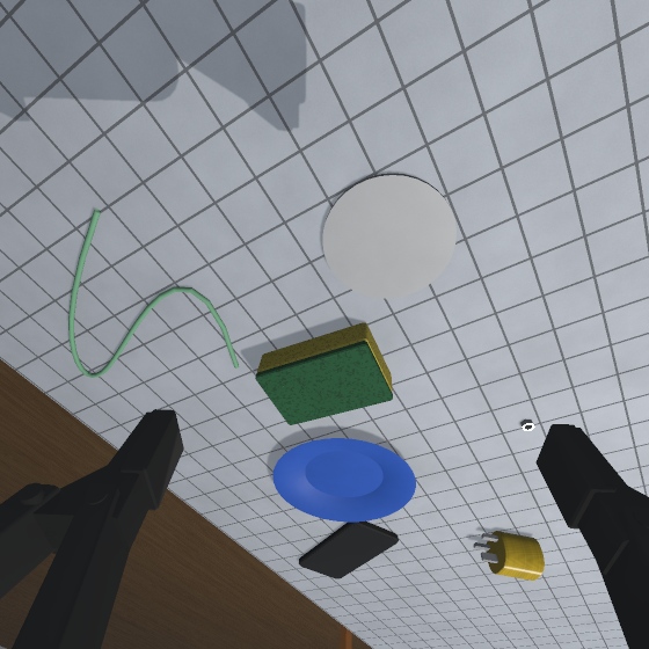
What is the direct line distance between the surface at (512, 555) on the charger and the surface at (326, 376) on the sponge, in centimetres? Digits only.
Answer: 32.1
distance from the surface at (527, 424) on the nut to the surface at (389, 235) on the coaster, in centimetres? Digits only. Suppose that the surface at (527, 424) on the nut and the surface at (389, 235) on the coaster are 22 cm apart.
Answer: 22
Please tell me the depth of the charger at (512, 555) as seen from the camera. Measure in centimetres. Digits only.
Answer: 44.3
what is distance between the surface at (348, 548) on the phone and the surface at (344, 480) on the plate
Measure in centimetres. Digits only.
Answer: 13.9
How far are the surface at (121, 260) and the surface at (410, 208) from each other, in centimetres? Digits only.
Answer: 21
